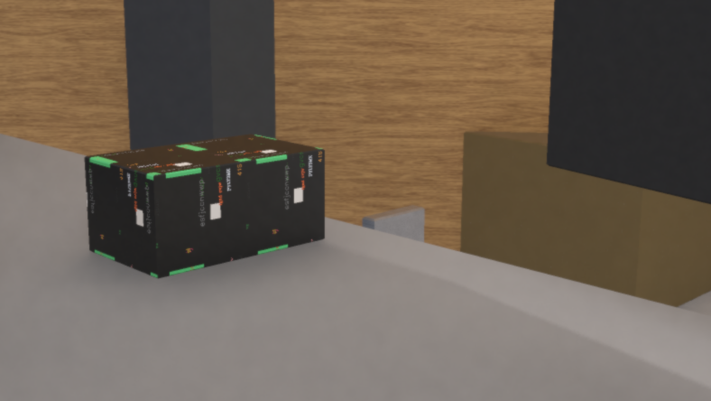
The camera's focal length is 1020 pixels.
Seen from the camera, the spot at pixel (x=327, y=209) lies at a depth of 3064 millimetres.
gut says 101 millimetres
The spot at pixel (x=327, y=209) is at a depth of 3064 millimetres.
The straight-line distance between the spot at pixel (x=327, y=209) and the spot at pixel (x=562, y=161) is 2571 millimetres.
